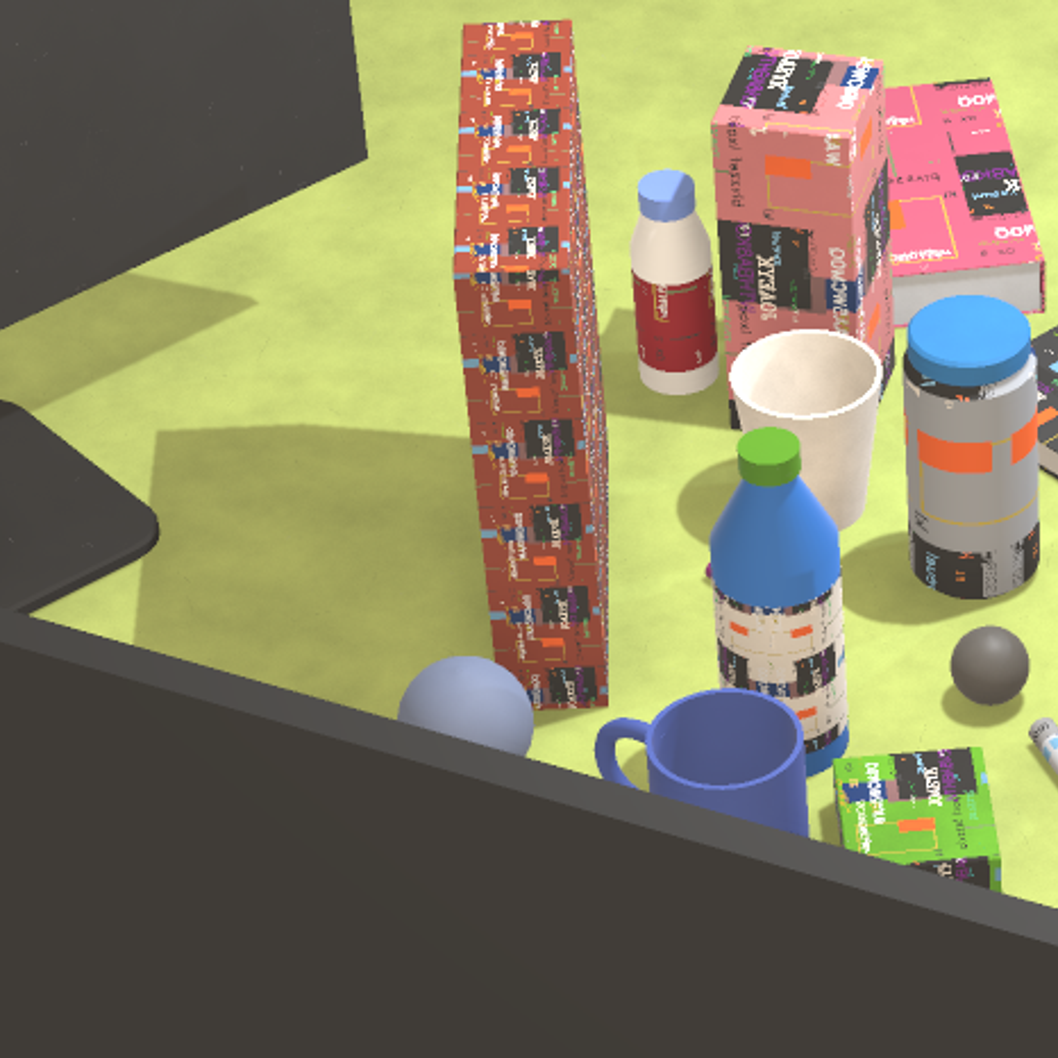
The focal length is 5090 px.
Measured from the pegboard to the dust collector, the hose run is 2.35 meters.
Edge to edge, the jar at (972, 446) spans 0.06 meters.
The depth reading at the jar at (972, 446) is 2.54 meters.
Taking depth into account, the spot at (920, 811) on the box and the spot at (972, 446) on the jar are 0.21 meters apart.
